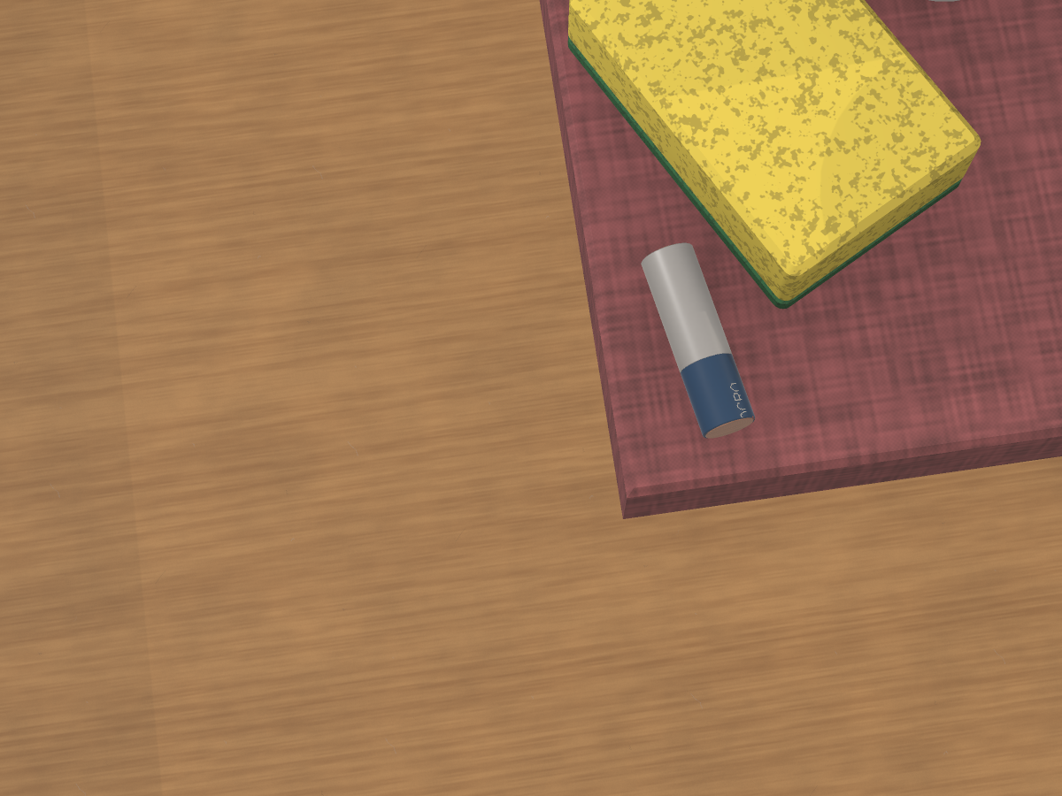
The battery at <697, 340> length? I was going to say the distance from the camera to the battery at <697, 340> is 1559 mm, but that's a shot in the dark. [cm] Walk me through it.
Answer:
Distance from the camera ≈ 54.6 cm
Edges: (664, 248), (731, 432)
Apparent span = √((731 − 664)² + (432 − 248)²) = 196 px
Focal length ≈ 2110 px
Real span = distance from the camera × apparent span / focal length = 54.6 × 196 / 2110 = 5.1 cm
